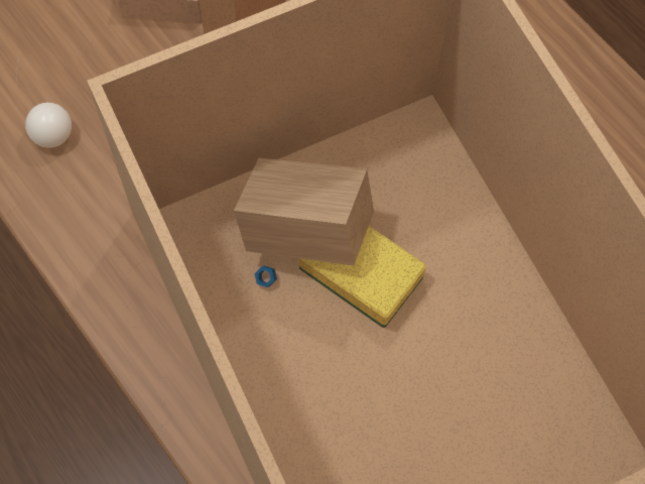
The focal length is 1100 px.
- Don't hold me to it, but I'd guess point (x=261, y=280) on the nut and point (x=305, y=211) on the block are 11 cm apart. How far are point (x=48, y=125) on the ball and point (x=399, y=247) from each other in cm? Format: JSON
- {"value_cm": 32.2}
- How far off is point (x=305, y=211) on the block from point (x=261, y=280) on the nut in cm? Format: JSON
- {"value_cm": 9.2}
